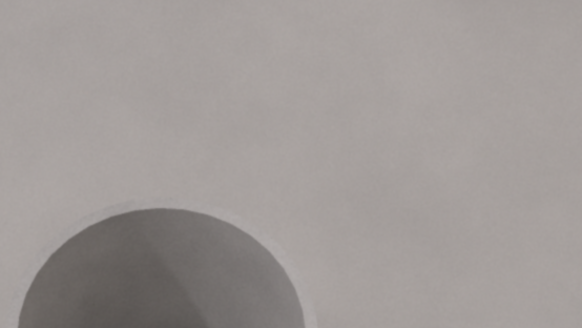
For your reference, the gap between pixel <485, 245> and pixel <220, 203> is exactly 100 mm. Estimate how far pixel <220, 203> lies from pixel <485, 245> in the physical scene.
100 mm
